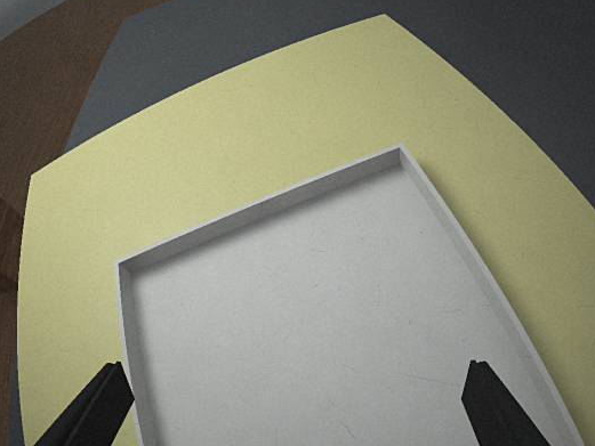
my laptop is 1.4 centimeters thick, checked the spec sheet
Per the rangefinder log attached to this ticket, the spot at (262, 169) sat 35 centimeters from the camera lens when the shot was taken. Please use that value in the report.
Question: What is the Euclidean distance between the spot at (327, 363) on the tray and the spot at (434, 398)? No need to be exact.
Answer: 7 centimeters

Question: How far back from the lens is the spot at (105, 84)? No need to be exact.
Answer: 53 centimeters

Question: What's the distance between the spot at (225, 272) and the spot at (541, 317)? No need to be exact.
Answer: 24 centimeters

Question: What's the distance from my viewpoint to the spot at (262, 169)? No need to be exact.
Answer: 35 centimeters

